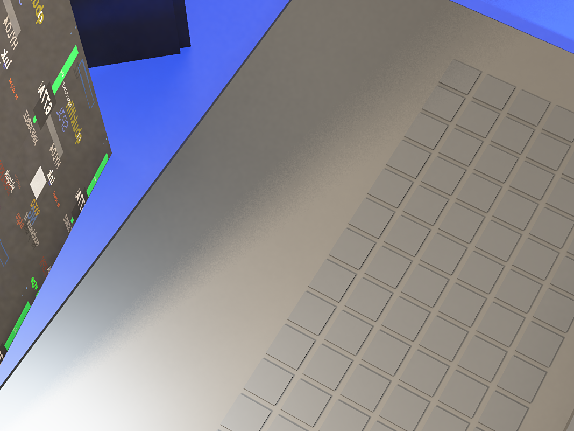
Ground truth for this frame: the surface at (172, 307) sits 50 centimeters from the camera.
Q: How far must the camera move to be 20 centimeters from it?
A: Going by the figure you gave, it's 30 centimeters.
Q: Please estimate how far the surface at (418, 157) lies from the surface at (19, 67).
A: Straight line: 20.2 centimeters.
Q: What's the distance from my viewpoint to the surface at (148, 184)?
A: The depth is 54.6 centimeters.
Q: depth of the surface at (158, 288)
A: It's 50.5 centimeters away.
